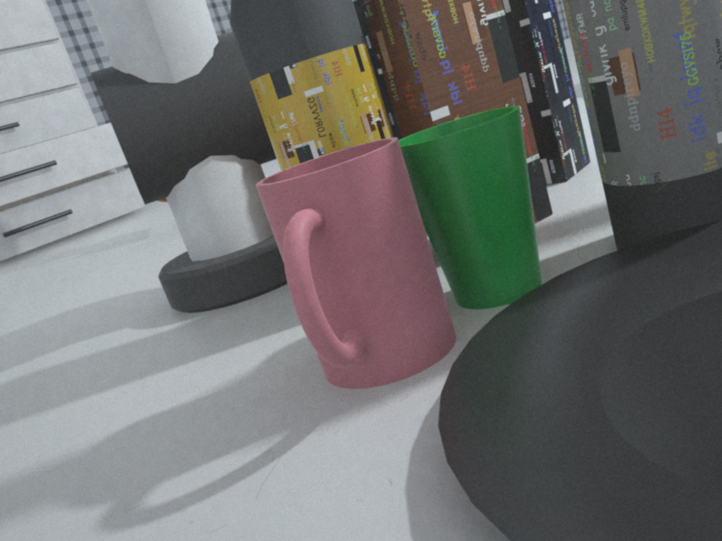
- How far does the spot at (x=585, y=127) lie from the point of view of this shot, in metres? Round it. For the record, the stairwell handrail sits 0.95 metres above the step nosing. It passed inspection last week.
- The spot at (x=585, y=127) sits about 0.78 metres away.
